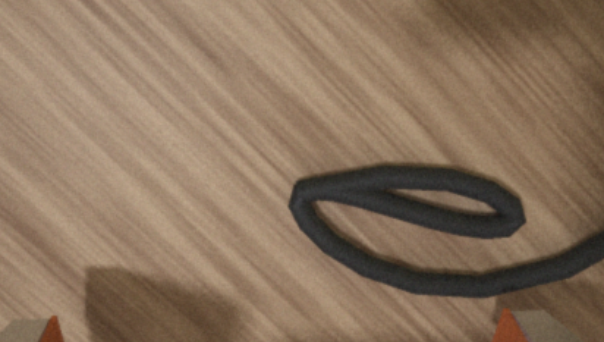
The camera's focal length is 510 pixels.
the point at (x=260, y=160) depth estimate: 12.5 cm
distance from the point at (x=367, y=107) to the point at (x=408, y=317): 5.6 cm
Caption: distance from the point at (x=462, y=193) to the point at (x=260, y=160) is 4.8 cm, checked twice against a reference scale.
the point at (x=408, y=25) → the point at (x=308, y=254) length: 6 cm
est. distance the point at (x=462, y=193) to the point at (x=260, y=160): 4.8 cm
